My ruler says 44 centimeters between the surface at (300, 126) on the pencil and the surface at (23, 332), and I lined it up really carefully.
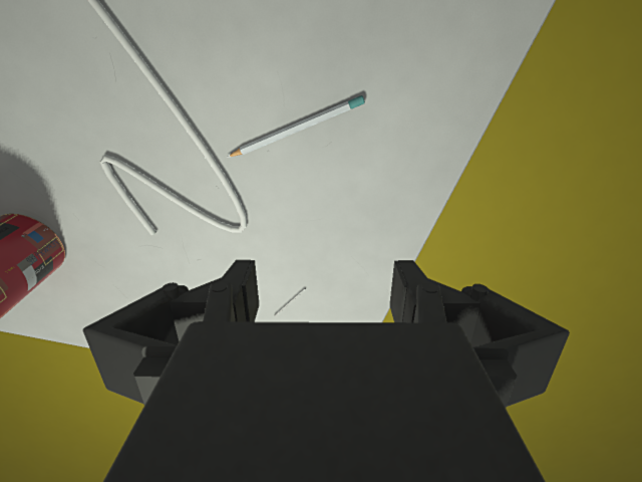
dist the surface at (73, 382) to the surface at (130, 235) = 170.8 centimeters
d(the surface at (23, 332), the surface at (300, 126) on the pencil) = 44 centimeters
